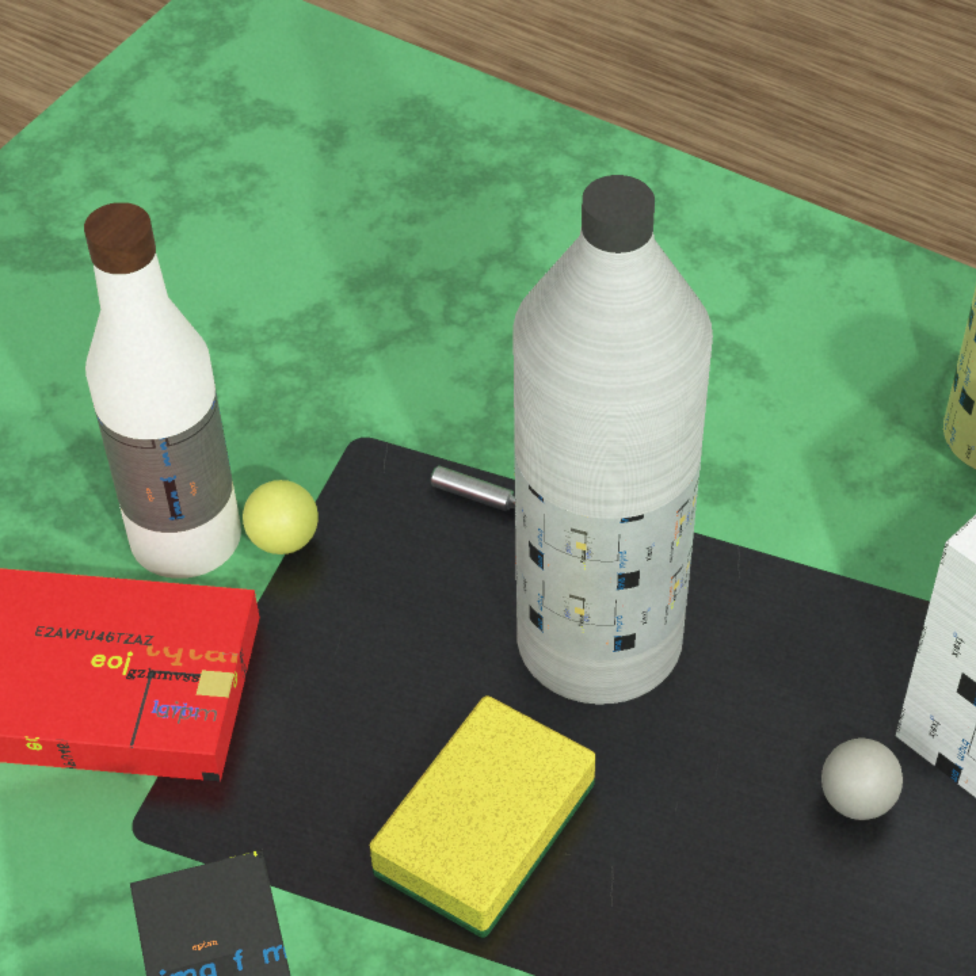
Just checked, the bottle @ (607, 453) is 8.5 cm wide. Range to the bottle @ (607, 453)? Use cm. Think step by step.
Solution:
Actual size = 8.5 cm (as stated)
Edge pixels: (514, 440), (701, 438)
Size in the image = sqrt((701 - 514)^2 + (440 - 438)^2) = 187 px
Focal length: about 2030 px
Distance from the camera = focal length * actual size / size in the image = 2030 * 8.5 / 187 = 92.3 cm
